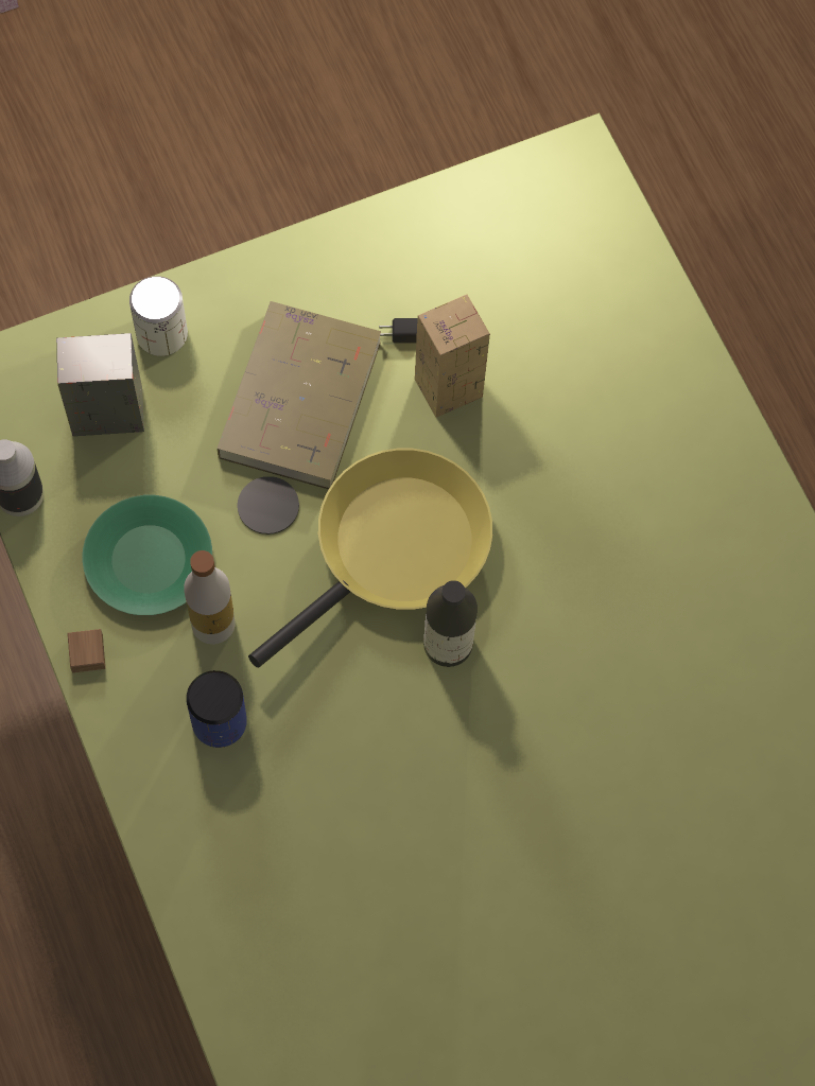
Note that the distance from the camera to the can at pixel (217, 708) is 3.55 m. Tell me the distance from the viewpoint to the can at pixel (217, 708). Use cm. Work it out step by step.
Depth = 355.0 cm (given)
There's nothing to calculate: the depth is 355.0 cm.
